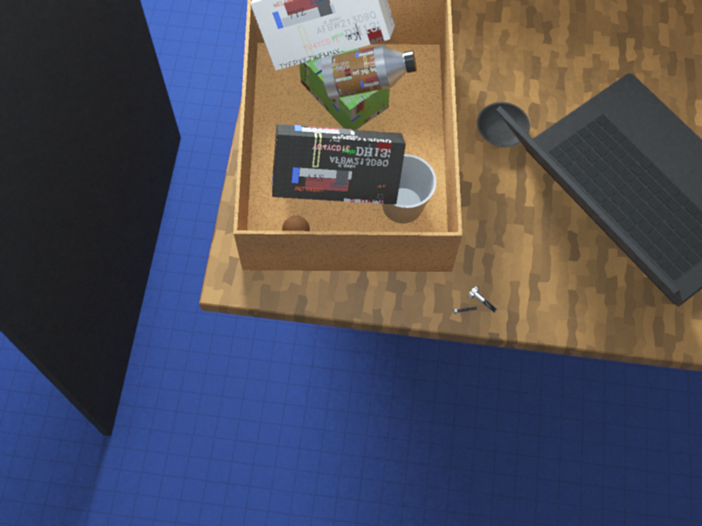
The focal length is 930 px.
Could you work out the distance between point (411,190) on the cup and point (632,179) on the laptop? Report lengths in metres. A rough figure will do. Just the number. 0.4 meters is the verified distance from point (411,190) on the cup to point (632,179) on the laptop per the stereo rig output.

0.4

